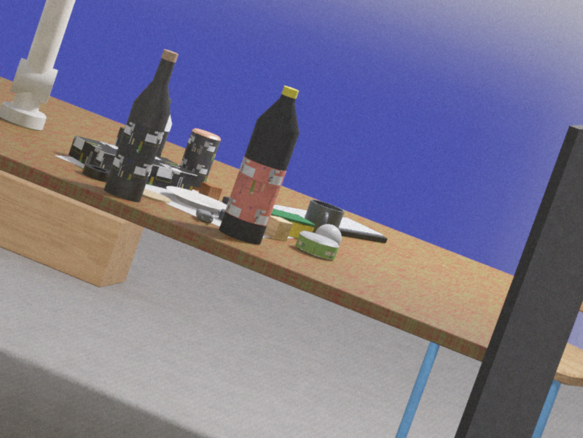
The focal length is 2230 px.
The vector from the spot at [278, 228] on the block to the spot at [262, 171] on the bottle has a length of 22 cm.
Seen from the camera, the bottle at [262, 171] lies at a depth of 436 cm.
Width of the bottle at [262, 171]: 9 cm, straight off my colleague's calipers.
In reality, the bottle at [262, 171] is 9 cm wide.
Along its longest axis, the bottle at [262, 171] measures 33 cm.
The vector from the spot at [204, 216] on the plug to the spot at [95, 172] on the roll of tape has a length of 26 cm.
